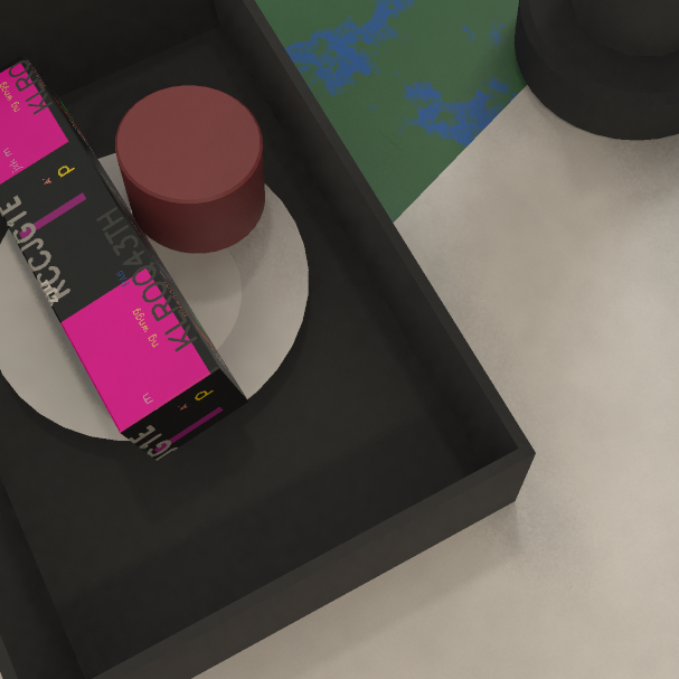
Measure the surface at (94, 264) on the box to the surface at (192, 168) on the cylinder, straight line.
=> 5.7 cm
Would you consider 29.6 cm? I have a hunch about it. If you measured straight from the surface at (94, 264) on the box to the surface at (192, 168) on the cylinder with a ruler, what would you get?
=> 5.7 cm
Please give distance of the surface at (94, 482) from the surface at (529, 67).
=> 29 cm
